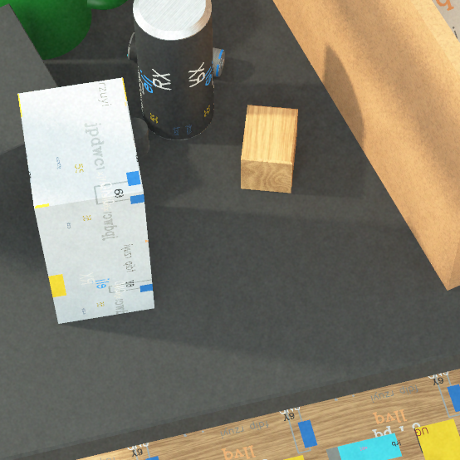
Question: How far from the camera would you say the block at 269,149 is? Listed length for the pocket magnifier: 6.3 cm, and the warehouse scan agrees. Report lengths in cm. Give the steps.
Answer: Physical span ≈ 6.0 cm
Opposite edges: (264, 190), (272, 107)
Span in pixels = sqrt((272 - 264)^2 + (190 - 107)^2) = 83 px
Focal length ≈ 1700 px
Depth = focal length * physical span / span in pixels = 1700 * 6.0 / 83 = 122.9 cm
